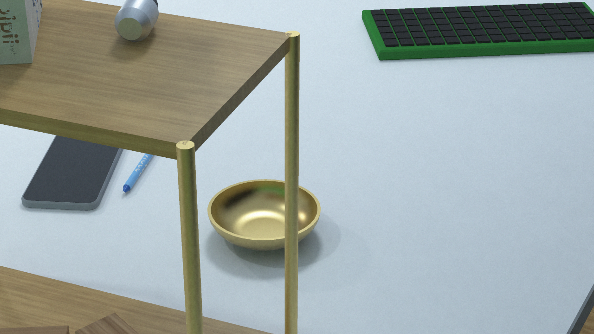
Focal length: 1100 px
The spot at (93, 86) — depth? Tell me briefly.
About 26.1 inches.
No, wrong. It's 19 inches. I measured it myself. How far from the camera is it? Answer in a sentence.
That's 19 inches.
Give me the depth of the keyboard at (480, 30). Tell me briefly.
Depth: 39.3 inches.
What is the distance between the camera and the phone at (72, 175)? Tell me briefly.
Depth: 31 inches.
